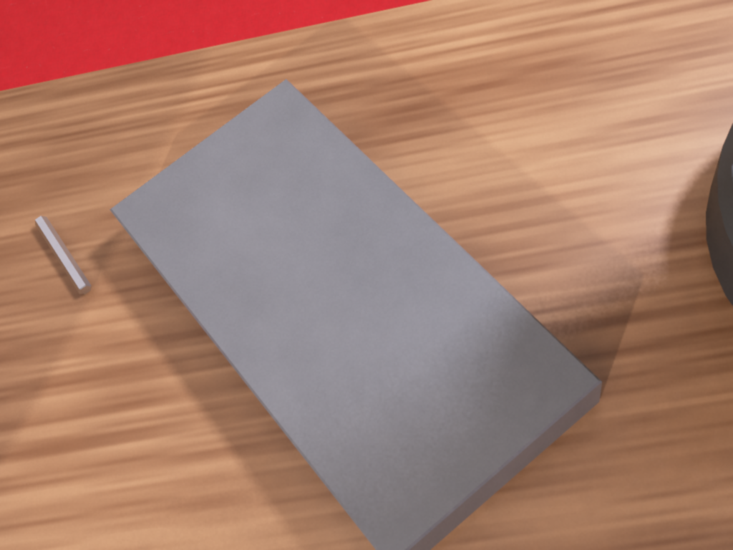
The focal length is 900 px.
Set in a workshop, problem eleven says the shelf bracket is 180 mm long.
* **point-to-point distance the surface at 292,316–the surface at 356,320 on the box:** 24 mm.
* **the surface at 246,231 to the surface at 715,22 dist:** 216 mm.
